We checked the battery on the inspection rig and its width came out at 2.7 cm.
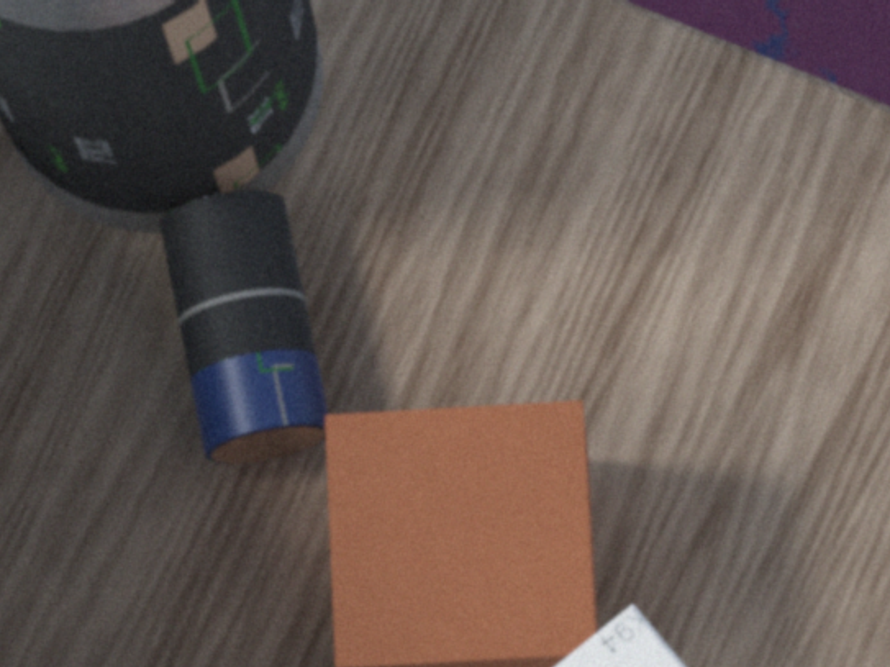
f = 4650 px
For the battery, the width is 2.7 cm.
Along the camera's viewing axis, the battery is 97.6 cm out.
